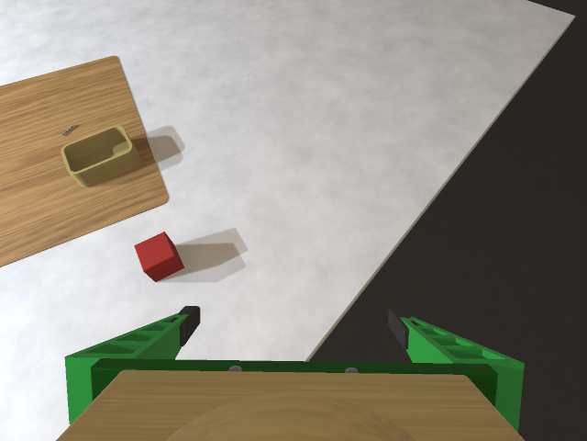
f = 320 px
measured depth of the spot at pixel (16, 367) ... 35 centimetres
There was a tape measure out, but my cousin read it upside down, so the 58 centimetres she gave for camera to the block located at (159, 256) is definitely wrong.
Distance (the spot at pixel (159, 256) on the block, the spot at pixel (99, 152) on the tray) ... 25 centimetres
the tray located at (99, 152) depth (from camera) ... 51 centimetres
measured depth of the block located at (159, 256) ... 38 centimetres
